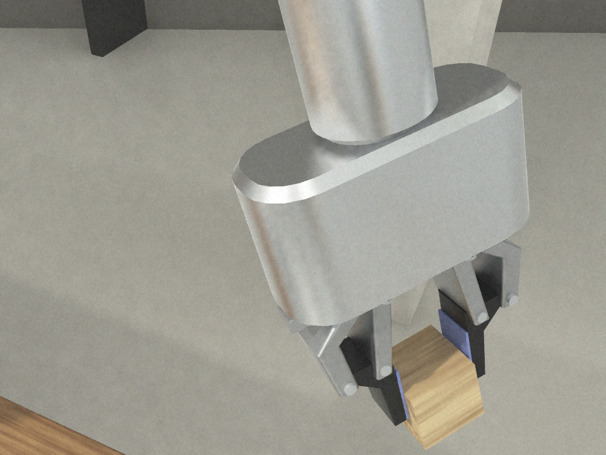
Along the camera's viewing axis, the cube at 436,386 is 9.9 in out.
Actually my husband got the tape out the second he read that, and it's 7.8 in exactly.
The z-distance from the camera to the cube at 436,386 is 7.8 in.
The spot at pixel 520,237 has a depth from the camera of 56.3 in.
